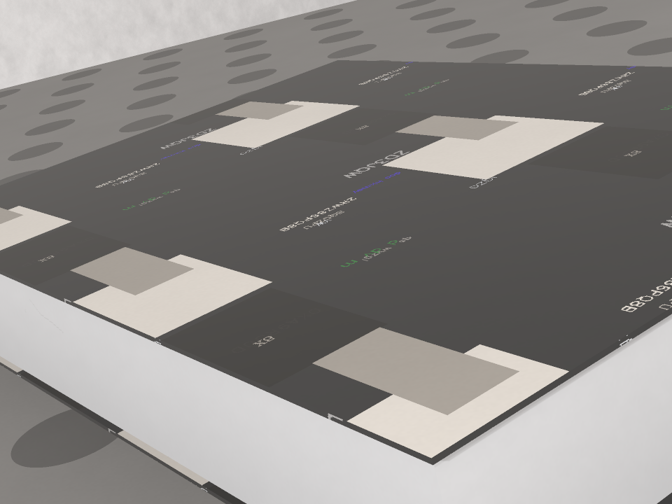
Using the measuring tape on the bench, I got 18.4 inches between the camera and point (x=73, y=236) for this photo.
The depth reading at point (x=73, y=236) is 18.4 inches.
